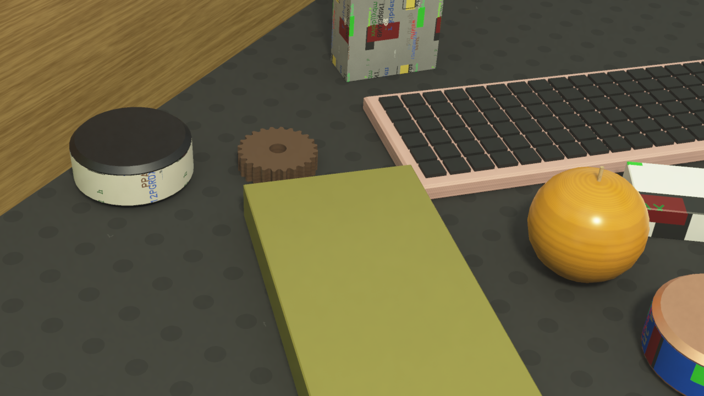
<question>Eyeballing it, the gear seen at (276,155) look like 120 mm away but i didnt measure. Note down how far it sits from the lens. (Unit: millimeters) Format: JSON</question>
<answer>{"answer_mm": 680}</answer>
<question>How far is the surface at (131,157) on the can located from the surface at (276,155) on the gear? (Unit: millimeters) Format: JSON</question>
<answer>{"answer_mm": 105}</answer>
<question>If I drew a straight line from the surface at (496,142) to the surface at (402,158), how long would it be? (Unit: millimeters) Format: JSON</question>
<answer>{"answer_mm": 76}</answer>
